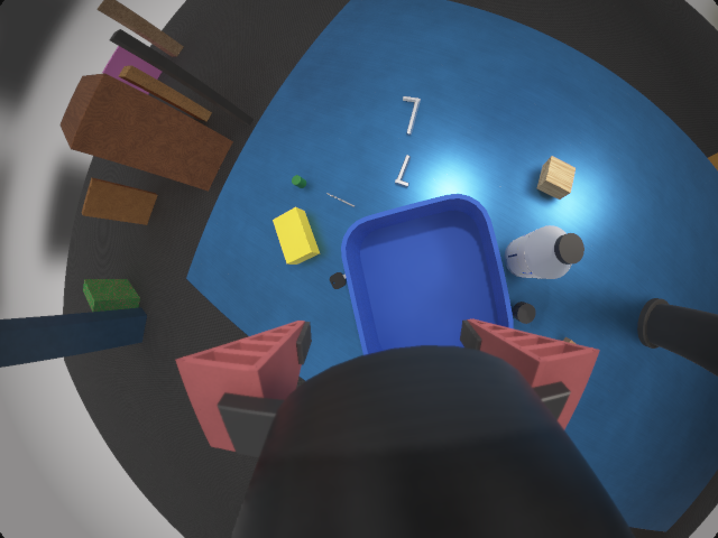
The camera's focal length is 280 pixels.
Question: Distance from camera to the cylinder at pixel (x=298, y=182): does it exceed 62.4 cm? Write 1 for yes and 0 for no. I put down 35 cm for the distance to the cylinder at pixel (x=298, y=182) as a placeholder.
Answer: 0

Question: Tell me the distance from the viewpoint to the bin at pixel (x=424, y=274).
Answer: 41.5 cm

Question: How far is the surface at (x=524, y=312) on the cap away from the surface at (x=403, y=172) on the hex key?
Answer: 28.4 cm

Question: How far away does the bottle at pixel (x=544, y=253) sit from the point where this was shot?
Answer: 24.4 cm

